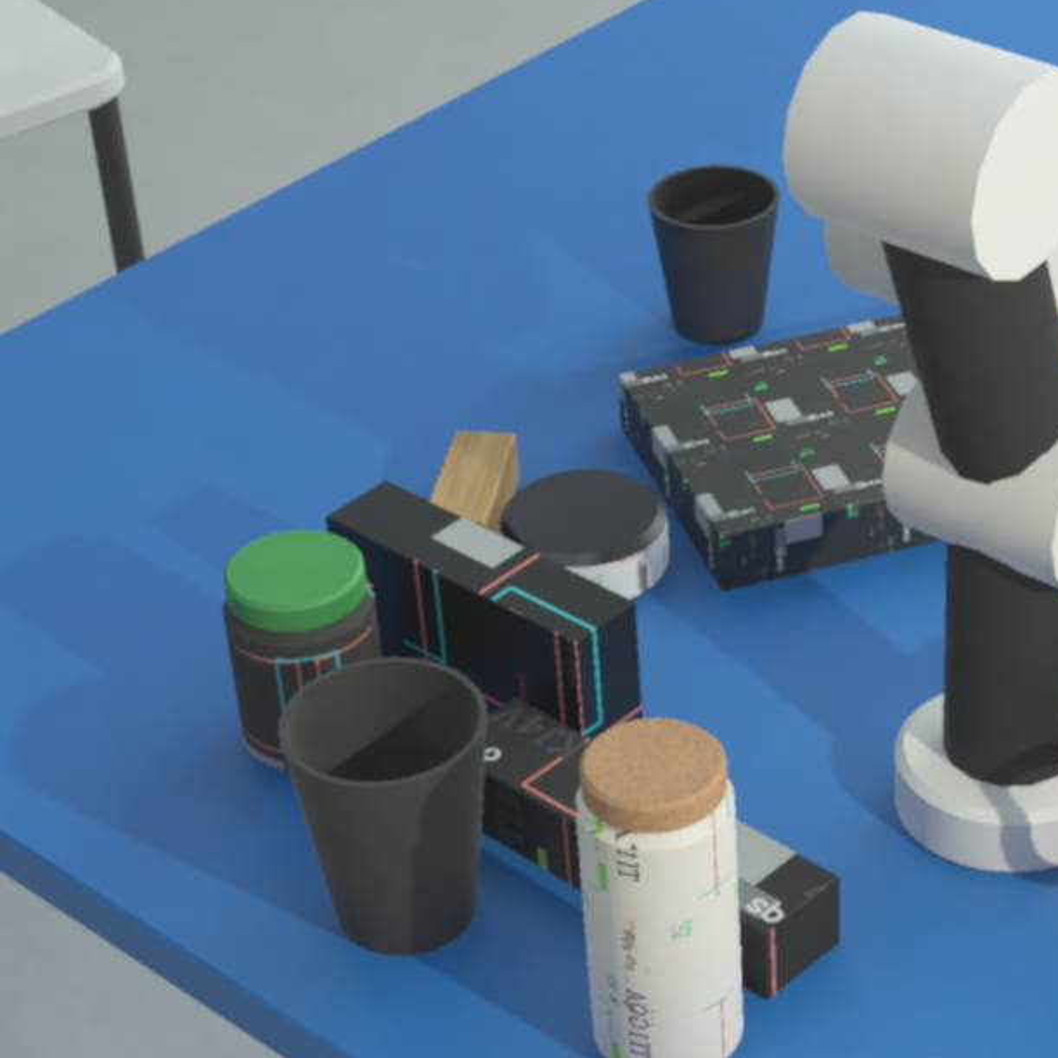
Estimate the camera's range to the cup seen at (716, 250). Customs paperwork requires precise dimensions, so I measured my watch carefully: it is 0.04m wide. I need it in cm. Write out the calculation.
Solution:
True size ≈ 6.3 cm
Edges: (658, 255), (771, 255)
Size in pixels = 771 - 658 = 113 px
Focal length ≈ 3030 px
Distance from the camera = focal length * true size / size in pixels = 3030 * 6.3 / 113 = 168.9 cm
